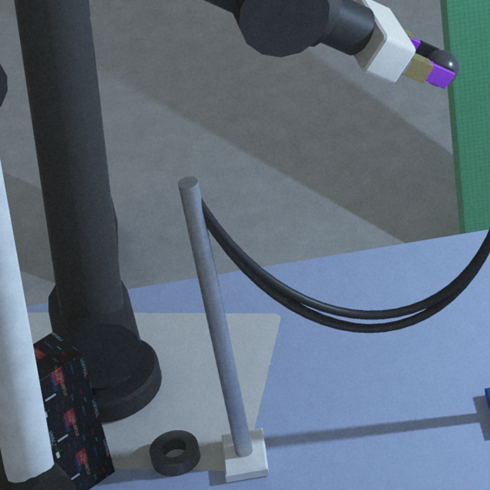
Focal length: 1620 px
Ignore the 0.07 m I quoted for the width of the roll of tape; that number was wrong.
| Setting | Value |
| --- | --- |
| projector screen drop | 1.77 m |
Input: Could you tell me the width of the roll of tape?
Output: Around 0.06 m, I'd say.
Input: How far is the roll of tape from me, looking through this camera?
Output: Around 2.02 m.
